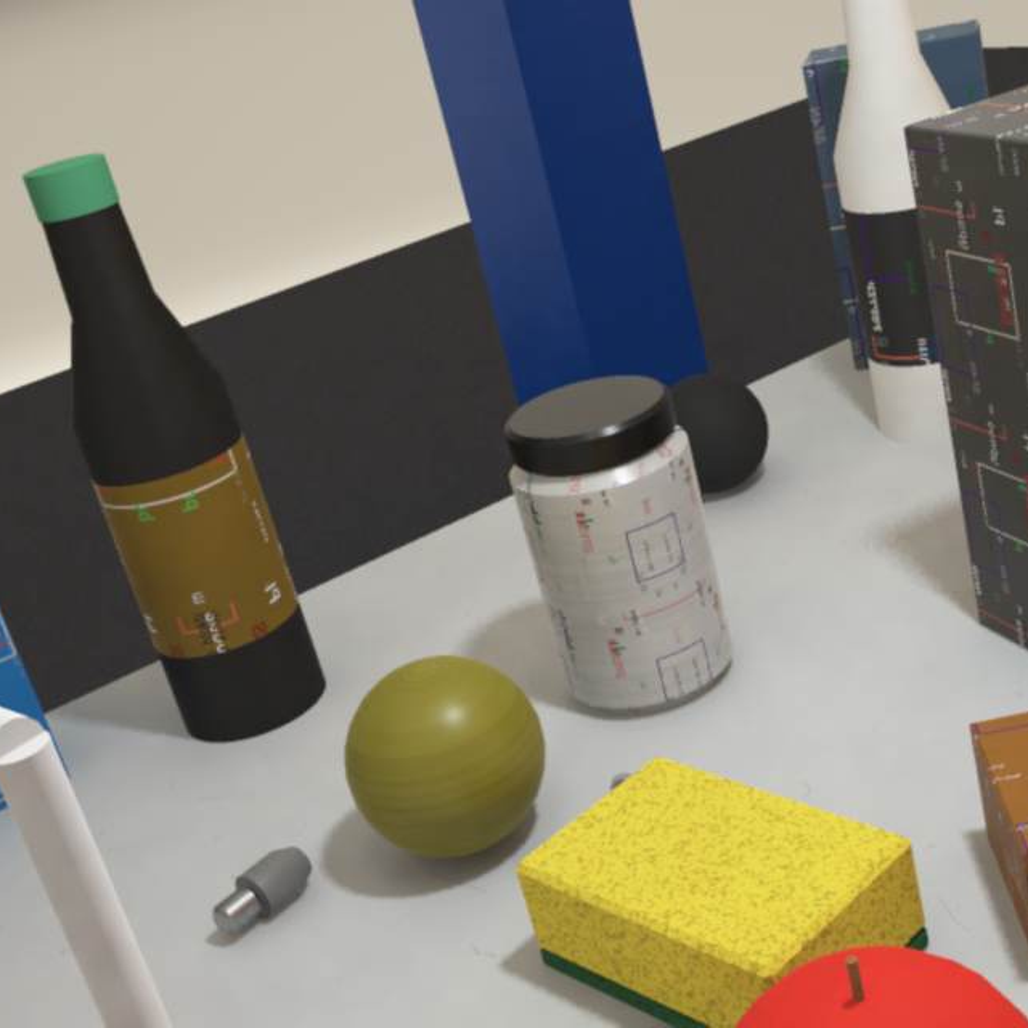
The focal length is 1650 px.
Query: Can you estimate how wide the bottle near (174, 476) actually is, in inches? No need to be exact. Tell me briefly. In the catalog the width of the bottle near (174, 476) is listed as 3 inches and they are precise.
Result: The width of the bottle near (174, 476) is 3 inches.
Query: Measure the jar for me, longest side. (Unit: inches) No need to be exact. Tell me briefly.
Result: The longest visible dimension of the jar is 6 inches.
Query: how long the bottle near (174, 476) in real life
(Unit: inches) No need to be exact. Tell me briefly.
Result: The overall length of the bottle near (174, 476) works out to 12 inches.
